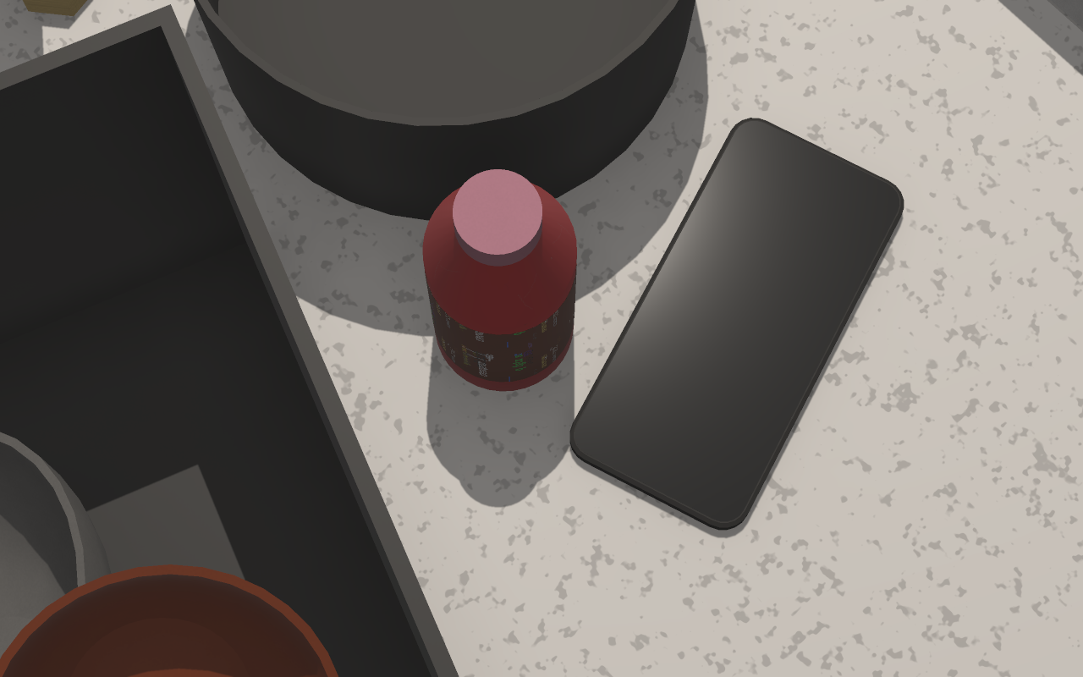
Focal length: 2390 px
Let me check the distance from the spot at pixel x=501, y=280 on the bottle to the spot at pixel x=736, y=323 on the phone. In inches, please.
5.5 inches
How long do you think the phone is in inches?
6.1 inches
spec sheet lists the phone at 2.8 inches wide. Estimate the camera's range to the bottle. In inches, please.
30.5 inches
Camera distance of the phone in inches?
34.6 inches
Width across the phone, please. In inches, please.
2.8 inches
